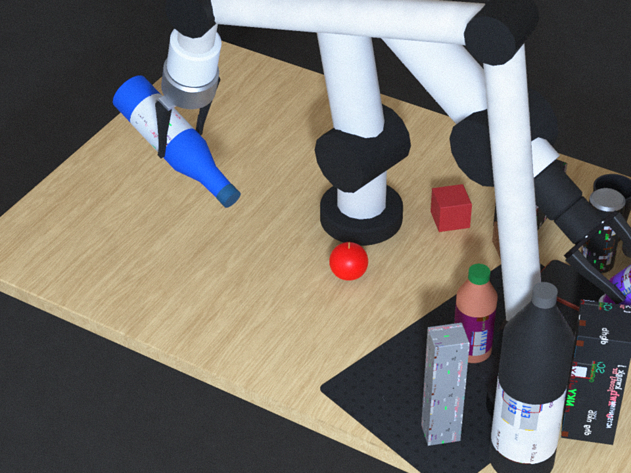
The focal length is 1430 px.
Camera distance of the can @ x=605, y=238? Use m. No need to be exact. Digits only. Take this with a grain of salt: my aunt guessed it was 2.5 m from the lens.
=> 2.2
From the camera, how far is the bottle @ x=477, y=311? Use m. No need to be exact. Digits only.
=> 2
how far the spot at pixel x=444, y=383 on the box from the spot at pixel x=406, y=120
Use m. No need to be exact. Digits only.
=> 0.7
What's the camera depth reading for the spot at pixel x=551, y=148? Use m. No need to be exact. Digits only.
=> 1.9
